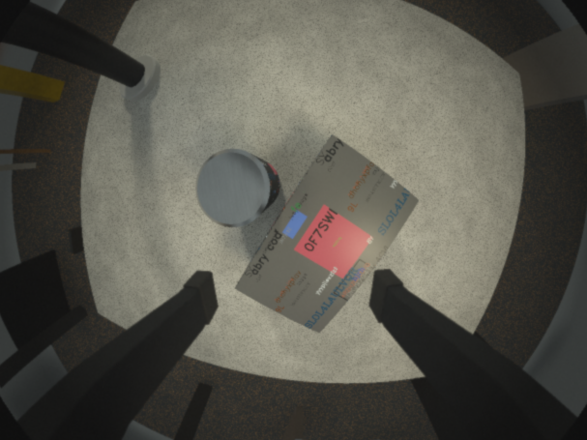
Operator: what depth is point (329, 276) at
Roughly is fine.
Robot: 0.22 m
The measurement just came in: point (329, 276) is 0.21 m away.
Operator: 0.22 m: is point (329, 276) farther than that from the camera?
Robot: No
